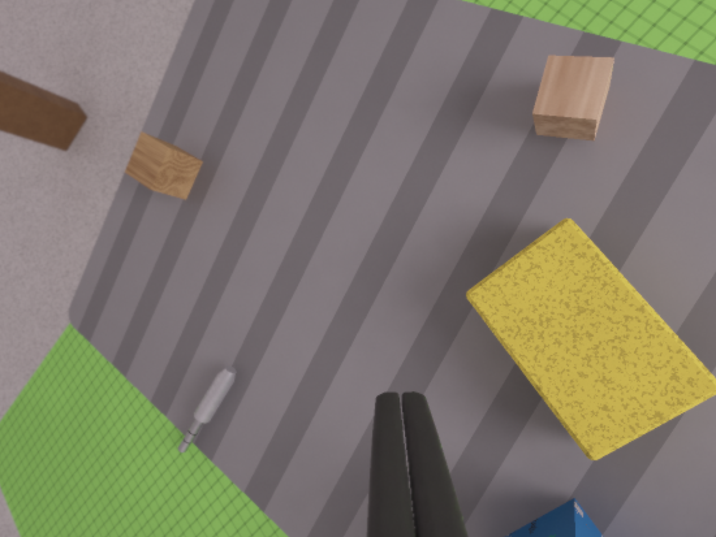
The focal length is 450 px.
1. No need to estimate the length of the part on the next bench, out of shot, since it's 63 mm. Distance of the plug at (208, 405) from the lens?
291 mm
